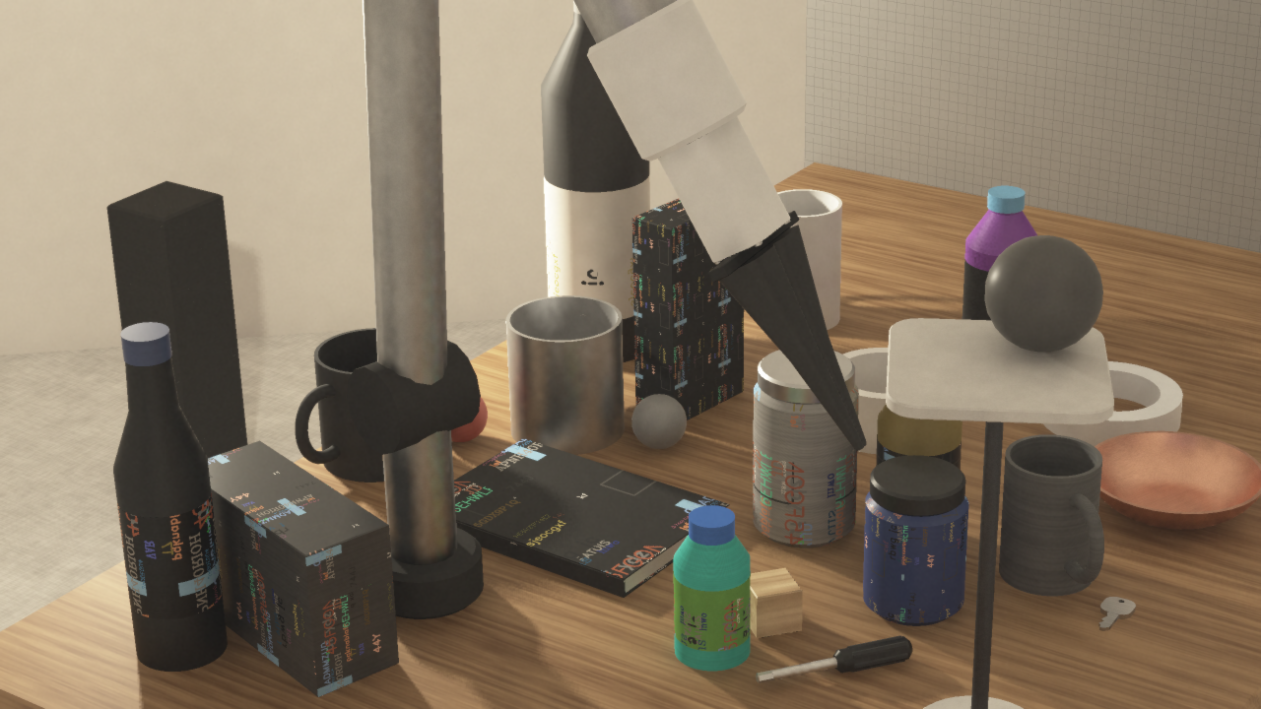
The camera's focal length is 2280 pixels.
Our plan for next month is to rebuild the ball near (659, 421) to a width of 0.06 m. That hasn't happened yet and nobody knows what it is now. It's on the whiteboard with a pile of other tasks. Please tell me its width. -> Somewhere near 0.04 m.
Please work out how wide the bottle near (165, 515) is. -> Something like 0.06 m.
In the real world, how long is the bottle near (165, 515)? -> My estimate is 0.24 m.
